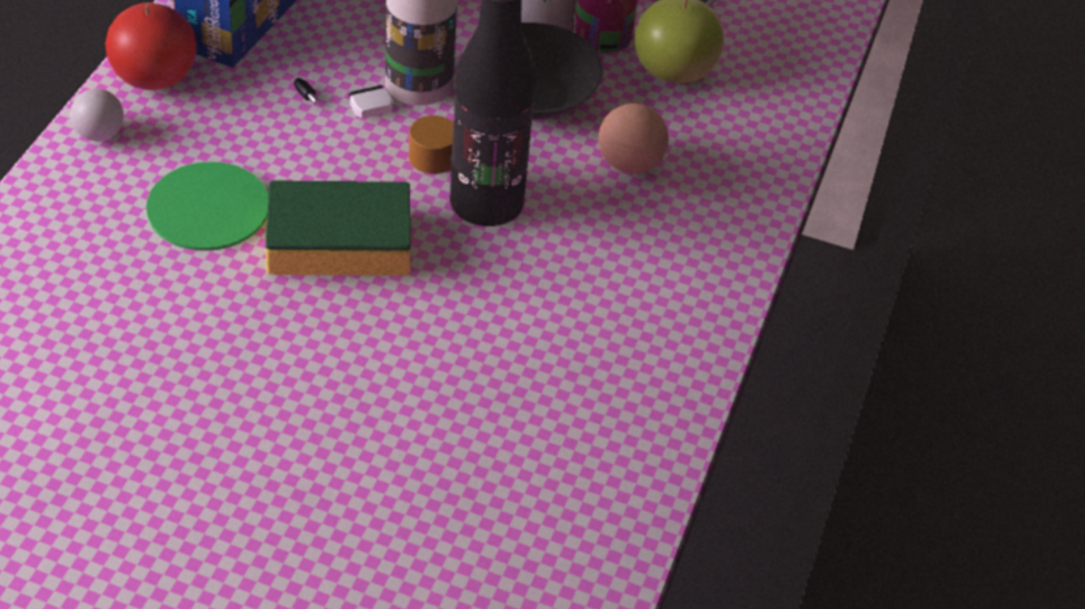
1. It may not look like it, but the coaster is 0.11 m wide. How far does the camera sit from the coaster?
1.7 m
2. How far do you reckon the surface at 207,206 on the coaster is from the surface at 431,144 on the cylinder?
0.22 m
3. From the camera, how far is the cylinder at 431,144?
1.73 m
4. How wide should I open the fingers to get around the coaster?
0.11 m
